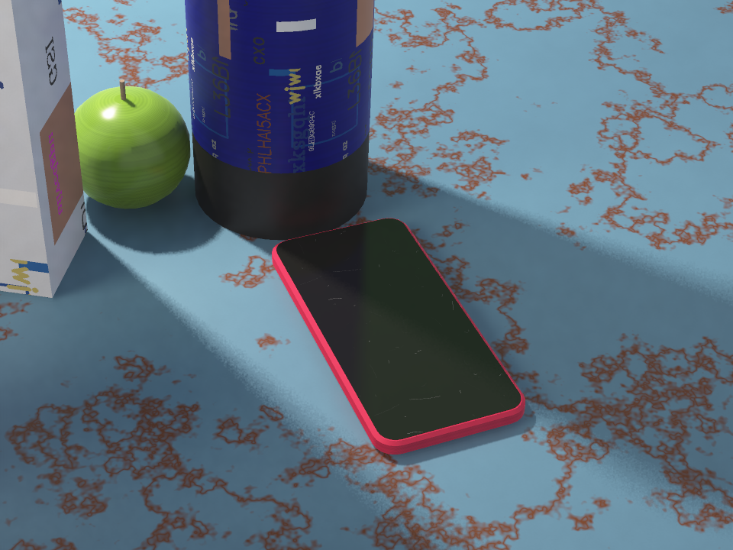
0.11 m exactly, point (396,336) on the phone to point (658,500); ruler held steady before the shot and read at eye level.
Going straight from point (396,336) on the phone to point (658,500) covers 0.11 m.
